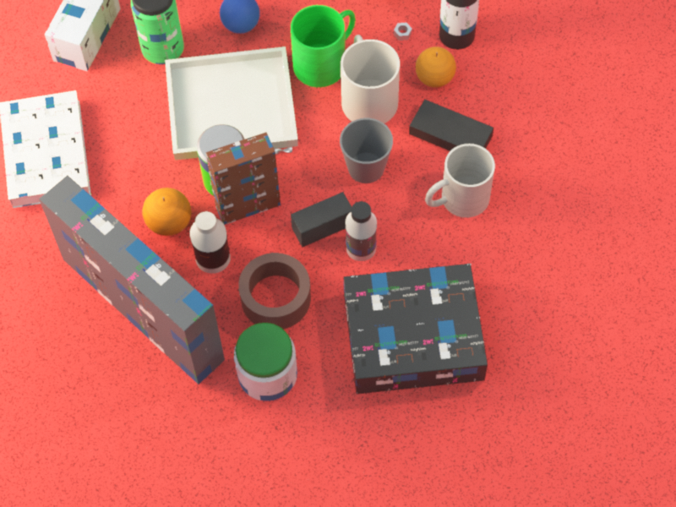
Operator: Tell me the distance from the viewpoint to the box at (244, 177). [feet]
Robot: 7.2
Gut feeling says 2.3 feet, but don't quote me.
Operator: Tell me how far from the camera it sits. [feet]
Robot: 7.2
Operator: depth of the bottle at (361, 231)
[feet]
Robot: 7.1
